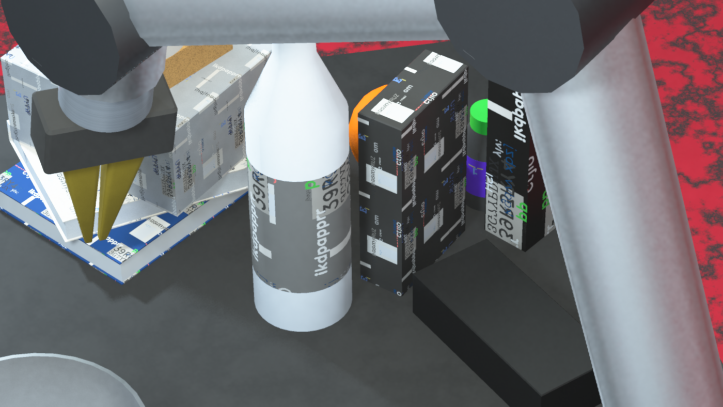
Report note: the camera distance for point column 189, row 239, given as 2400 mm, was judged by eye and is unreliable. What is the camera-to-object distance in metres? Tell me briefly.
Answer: 1.99 meters from the camera.
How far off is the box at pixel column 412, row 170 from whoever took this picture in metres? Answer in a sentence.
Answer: That's 1.87 meters.
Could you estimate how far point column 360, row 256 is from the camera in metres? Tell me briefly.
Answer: Depth: 1.94 meters.
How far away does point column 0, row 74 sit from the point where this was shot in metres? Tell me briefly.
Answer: 3.3 meters, roughly.
